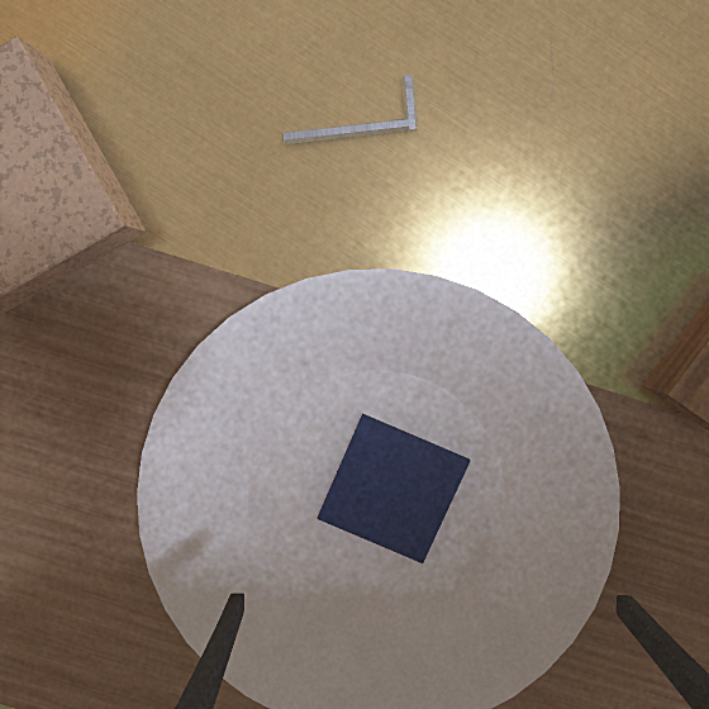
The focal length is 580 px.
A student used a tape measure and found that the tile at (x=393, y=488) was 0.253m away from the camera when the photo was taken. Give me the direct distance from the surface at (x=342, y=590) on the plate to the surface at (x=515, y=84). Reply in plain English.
0.232m
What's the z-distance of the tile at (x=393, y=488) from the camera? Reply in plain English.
0.253m from the camera.
